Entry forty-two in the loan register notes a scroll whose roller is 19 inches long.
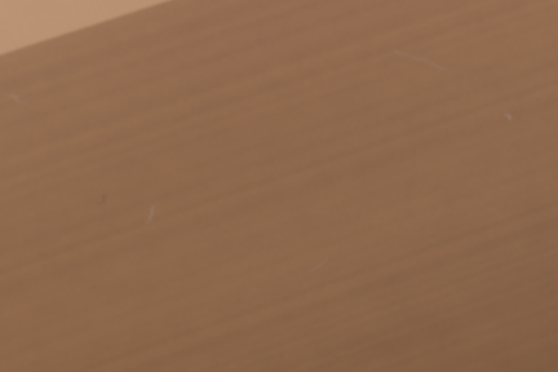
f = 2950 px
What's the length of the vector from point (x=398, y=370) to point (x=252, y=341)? 1 inch
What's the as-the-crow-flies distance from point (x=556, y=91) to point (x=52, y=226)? 2.4 inches
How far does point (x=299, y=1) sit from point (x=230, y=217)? 1.3 inches
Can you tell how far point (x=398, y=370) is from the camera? 14.6 inches
